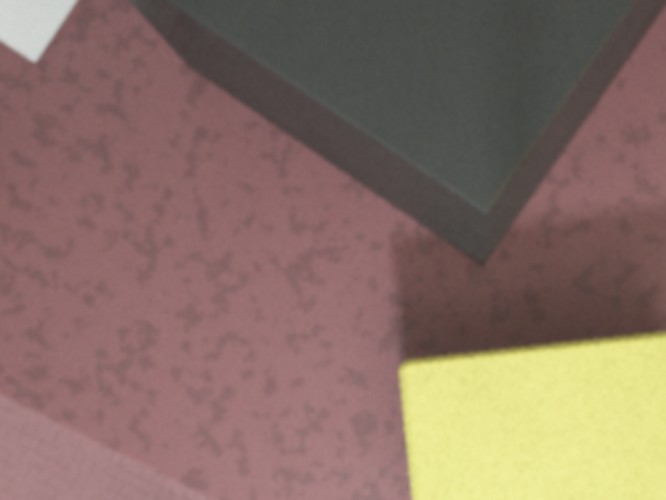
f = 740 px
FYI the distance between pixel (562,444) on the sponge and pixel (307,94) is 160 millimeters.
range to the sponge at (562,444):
275 millimeters
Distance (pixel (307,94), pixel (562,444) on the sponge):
160 millimeters
